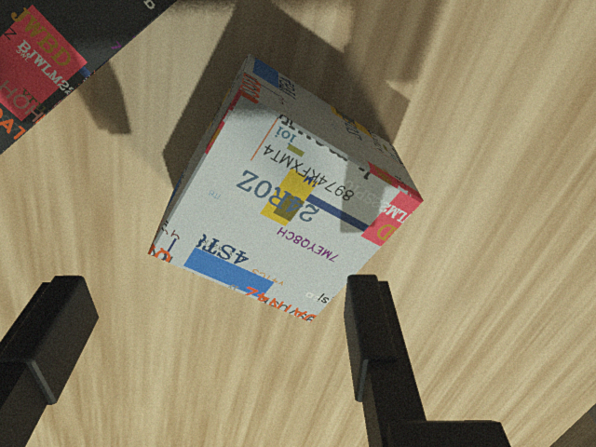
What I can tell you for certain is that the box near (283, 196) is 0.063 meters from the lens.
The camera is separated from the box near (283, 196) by 0.063 meters.
